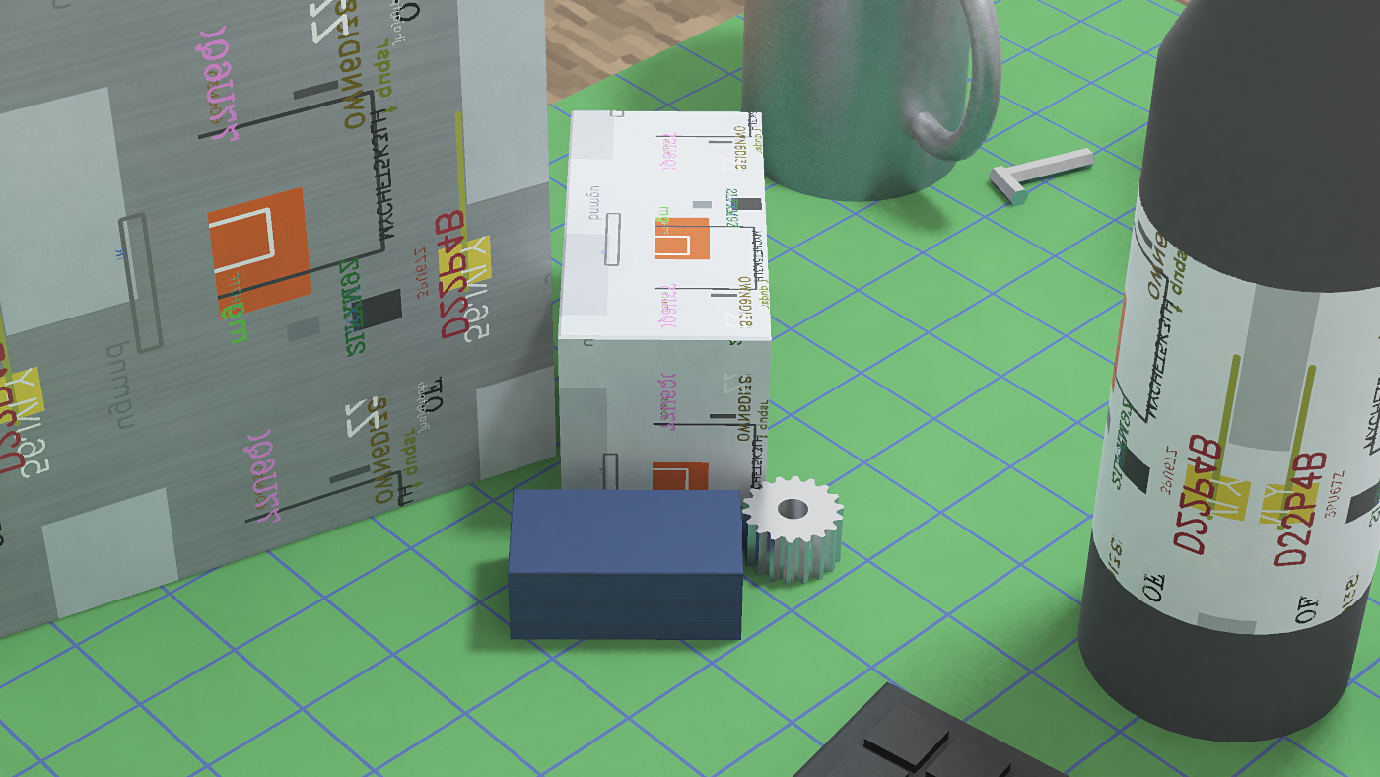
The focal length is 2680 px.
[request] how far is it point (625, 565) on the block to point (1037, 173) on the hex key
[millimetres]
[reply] About 267mm
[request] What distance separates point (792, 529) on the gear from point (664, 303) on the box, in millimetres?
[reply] About 74mm
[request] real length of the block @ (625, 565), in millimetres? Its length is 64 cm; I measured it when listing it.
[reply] It looks closer to 64mm, so I'd double-check that 64 cm.
